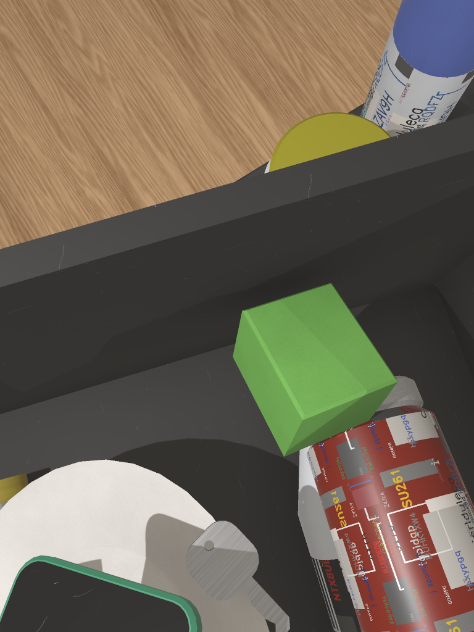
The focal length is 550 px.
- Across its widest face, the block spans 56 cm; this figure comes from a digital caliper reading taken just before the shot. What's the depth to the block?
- 211 millimetres from the camera.
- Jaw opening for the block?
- About 56 millimetres, going by the photo. Is 56 cm a typo?
